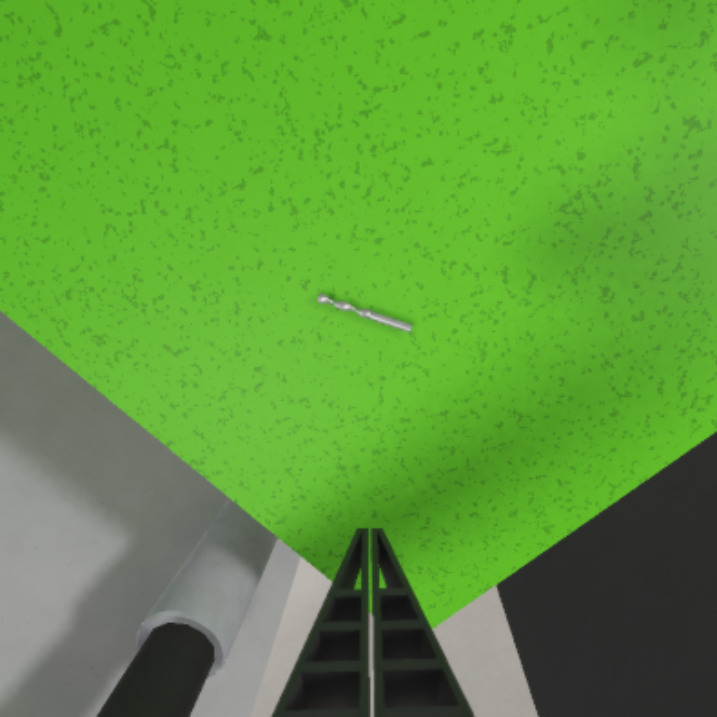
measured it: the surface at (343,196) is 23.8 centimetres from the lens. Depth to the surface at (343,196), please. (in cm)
23.8
